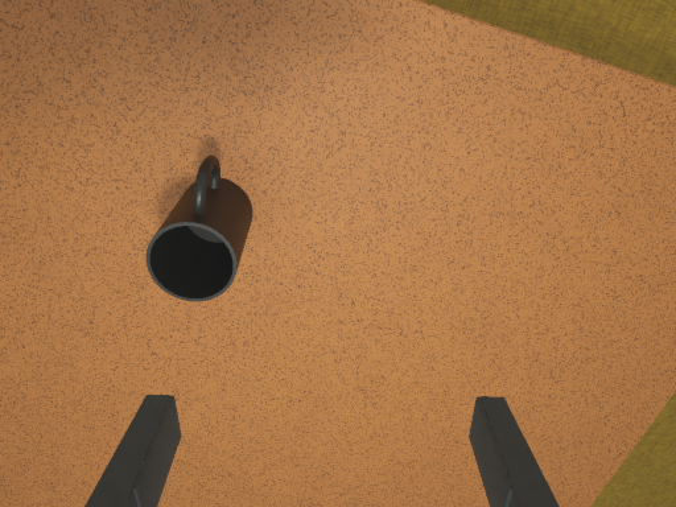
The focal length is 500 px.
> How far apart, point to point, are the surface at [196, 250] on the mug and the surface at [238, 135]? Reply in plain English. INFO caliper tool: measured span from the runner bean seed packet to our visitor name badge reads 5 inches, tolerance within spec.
The distance is about 4.6 inches.
